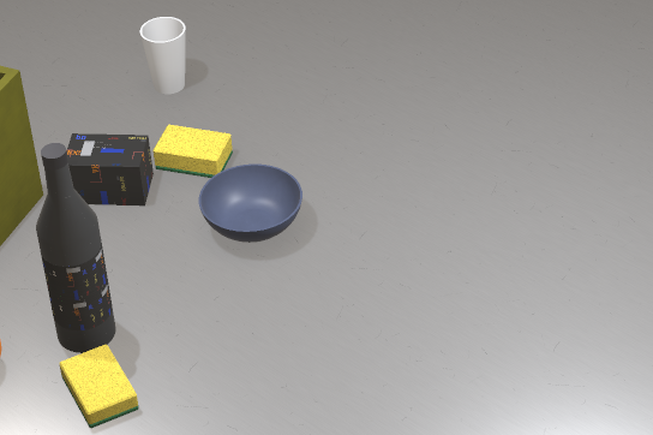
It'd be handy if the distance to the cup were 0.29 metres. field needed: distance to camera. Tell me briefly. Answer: Maybe 2.5 metres.
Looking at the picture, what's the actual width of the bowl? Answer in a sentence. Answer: My estimate is 0.14 metres.
